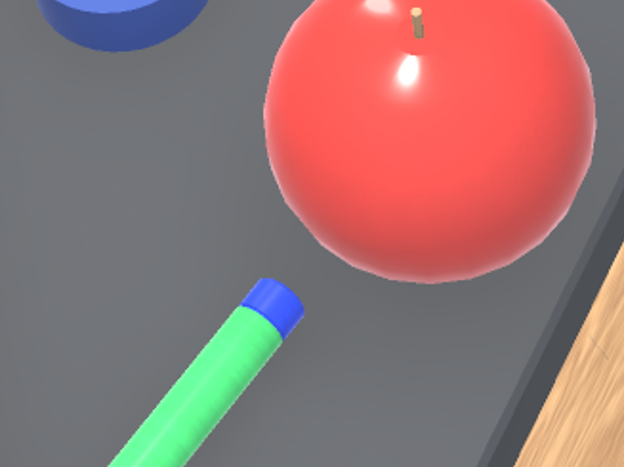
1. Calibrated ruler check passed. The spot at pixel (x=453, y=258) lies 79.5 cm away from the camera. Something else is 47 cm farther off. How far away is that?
It works out to 126.5 cm.
